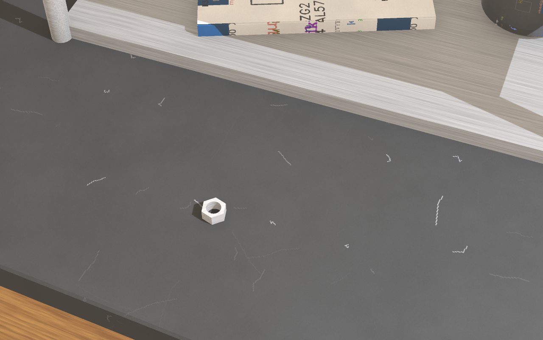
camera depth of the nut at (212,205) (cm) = 74.5
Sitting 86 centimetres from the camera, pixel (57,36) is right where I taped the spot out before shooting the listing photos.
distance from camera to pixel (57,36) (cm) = 86
